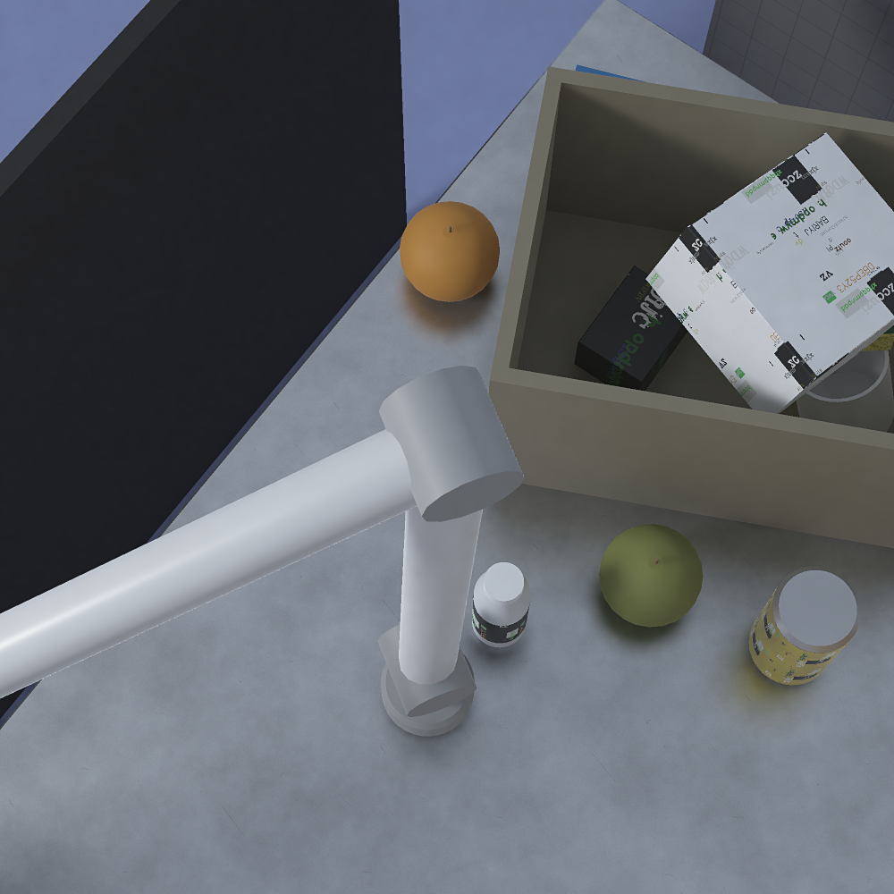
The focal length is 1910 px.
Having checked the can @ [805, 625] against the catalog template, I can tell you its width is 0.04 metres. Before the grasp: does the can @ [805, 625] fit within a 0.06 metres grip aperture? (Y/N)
Y

